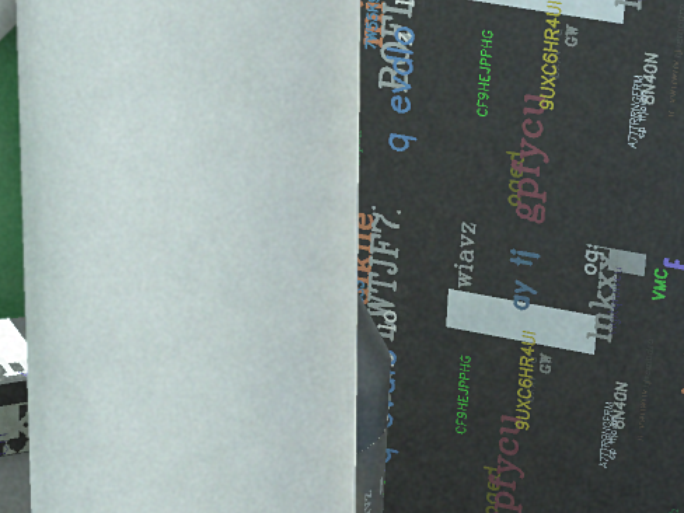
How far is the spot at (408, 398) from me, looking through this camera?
about 103 cm
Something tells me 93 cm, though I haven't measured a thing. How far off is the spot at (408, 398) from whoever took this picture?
about 103 cm
